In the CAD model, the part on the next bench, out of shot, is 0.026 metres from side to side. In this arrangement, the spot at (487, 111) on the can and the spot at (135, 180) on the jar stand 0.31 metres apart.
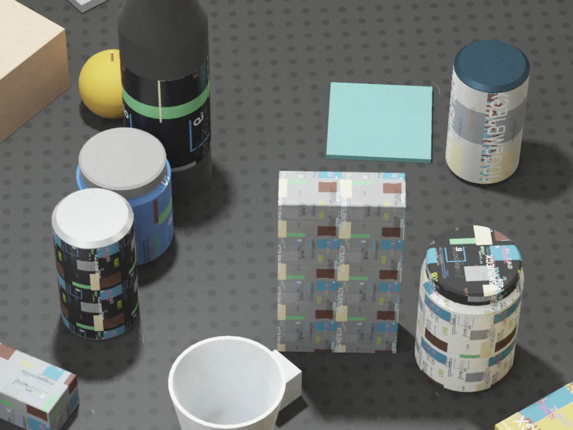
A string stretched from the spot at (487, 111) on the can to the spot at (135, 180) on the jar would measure 0.31 metres.
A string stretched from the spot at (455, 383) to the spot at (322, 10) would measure 0.48 metres.
